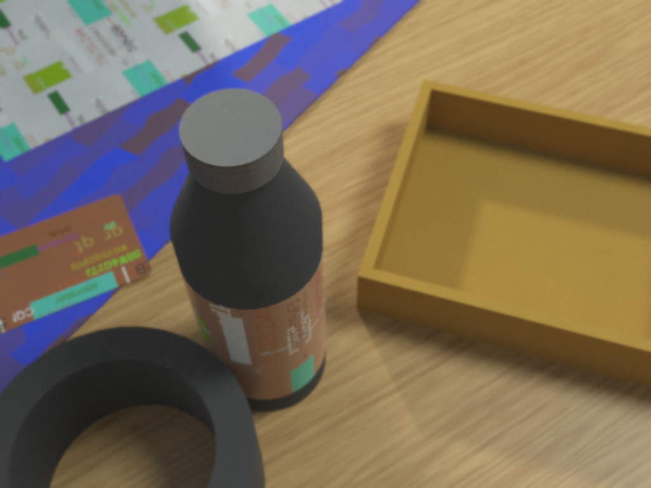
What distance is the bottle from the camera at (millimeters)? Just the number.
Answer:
253
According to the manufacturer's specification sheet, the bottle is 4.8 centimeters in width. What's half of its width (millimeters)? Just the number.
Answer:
24
